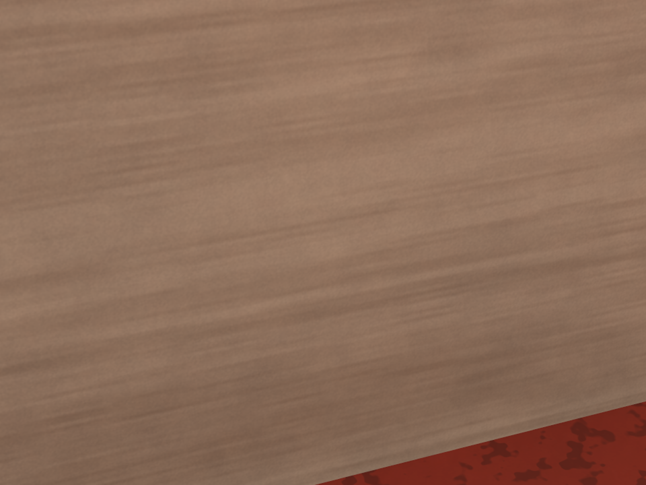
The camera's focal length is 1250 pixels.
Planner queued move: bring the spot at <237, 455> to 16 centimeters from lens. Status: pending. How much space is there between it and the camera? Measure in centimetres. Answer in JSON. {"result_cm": 30.6}
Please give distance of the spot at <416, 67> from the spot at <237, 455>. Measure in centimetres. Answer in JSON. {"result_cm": 10.5}
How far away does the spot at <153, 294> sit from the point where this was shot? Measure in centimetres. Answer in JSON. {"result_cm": 27.3}
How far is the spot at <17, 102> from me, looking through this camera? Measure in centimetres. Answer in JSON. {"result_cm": 23.9}
